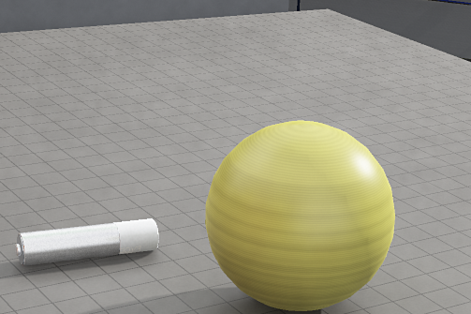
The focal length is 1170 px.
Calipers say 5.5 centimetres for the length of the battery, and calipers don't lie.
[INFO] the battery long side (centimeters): 5.5
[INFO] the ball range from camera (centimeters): 39.1
